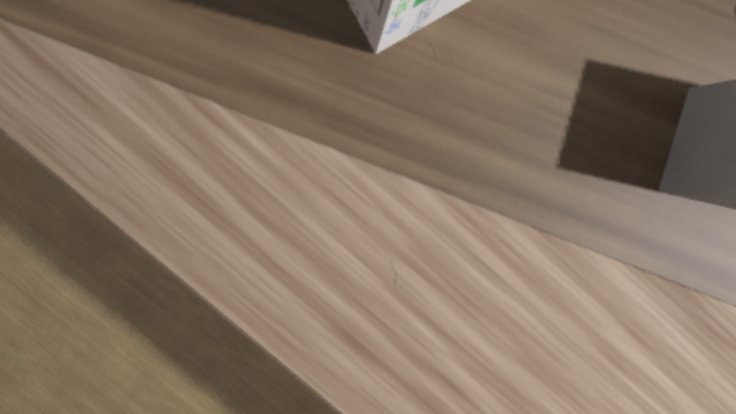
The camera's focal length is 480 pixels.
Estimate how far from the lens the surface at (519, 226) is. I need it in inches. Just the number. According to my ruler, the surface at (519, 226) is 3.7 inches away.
3.7
